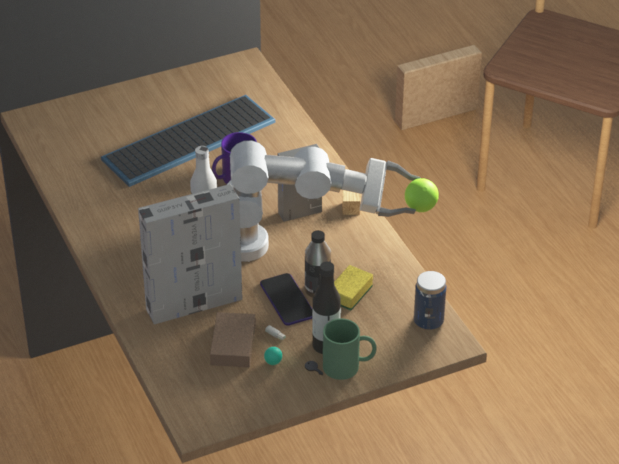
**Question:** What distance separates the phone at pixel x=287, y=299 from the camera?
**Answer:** It's about 3.92 meters away.

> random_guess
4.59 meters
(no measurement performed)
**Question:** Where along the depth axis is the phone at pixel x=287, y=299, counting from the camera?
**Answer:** The phone at pixel x=287, y=299 sits about 3.92 meters away.

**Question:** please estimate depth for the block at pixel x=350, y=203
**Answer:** It's about 4.13 meters away.

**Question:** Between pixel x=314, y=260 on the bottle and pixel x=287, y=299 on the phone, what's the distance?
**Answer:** About 0.12 meters, straight-line.

